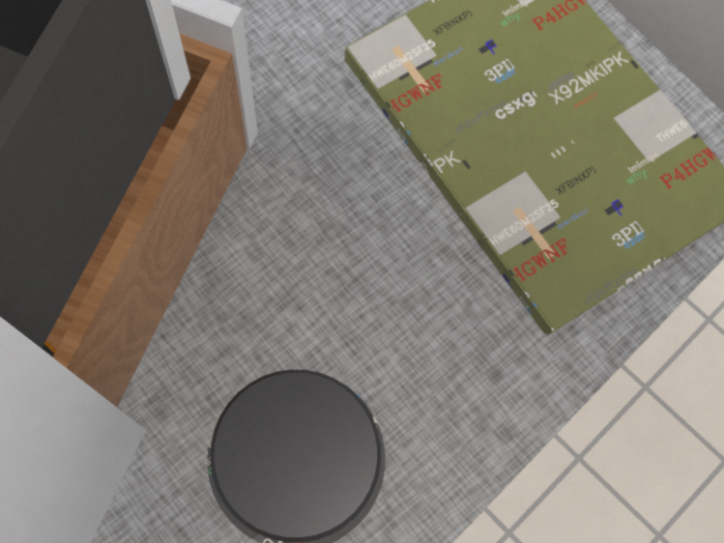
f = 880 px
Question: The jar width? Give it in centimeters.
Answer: 7.8 cm.

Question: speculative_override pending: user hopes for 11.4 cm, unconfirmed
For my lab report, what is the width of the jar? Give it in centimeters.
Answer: 7.8 cm.

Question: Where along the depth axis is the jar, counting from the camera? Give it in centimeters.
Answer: 39.1 cm.

